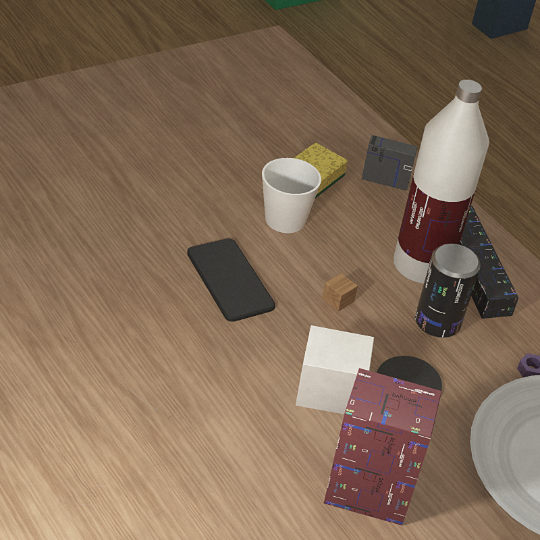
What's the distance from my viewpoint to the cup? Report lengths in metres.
1.543
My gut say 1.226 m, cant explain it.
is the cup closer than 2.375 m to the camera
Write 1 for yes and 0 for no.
1
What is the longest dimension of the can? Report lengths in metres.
0.133
